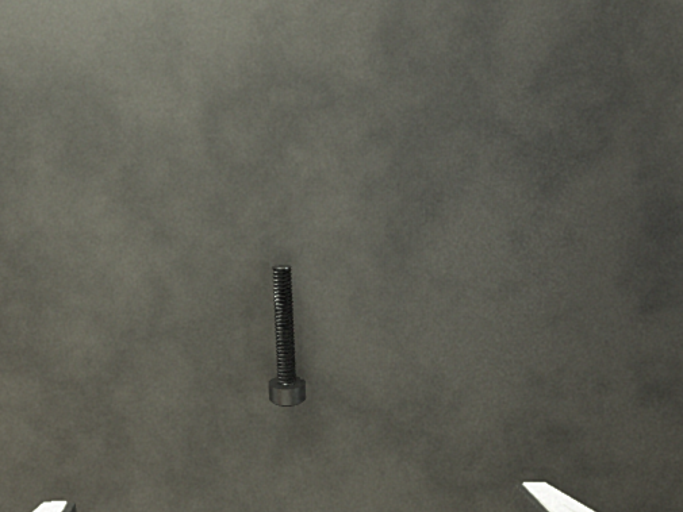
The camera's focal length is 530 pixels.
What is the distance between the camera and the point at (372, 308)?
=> 22.2 cm
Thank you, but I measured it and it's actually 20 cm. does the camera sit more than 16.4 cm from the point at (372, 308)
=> yes
